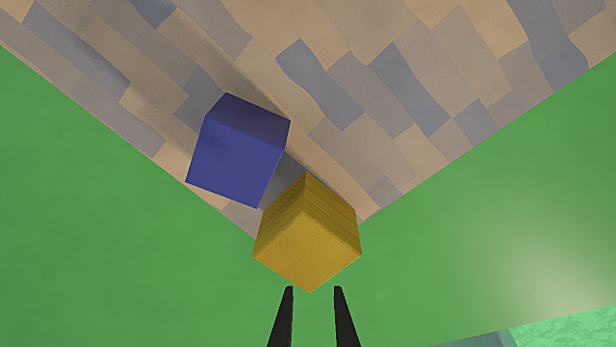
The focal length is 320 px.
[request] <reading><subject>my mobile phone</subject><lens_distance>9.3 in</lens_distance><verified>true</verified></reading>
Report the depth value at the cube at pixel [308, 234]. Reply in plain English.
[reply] The cube at pixel [308, 234] sits about 6.3 in away.
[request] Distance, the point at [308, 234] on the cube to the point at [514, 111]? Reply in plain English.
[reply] approx 4.9 in
